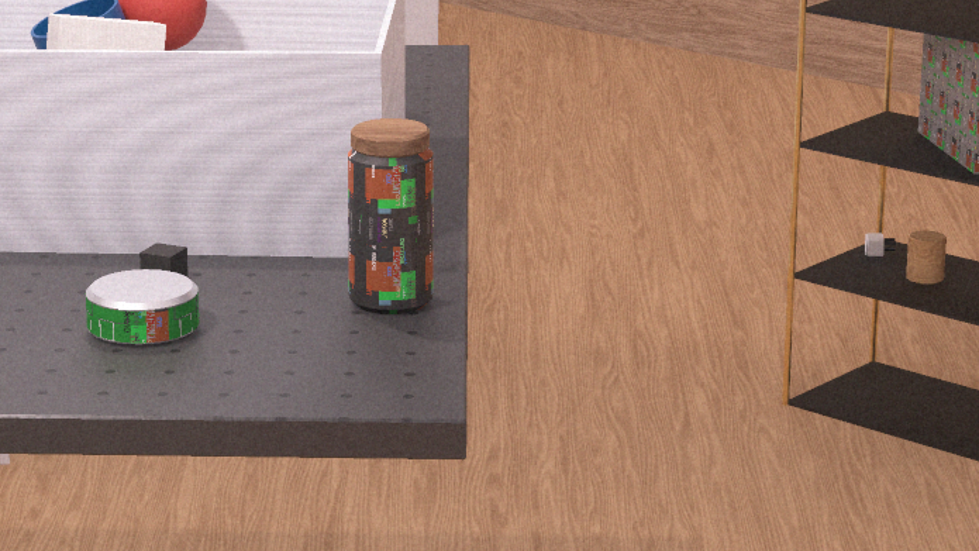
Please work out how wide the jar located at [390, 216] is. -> 6cm
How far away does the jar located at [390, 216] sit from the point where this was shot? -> 210cm
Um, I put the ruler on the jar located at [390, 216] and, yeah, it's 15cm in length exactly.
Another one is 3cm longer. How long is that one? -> 18cm
